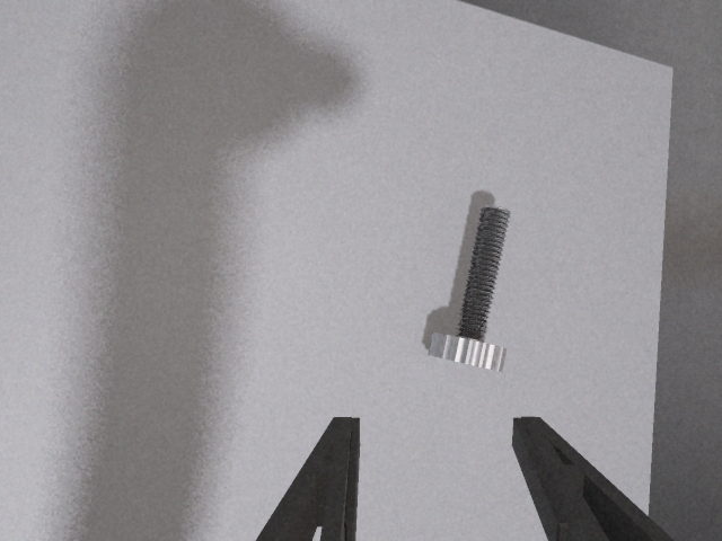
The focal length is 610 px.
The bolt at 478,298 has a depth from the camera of 39 centimeters.
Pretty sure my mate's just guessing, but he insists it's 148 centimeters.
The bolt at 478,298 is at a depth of 39 centimeters.
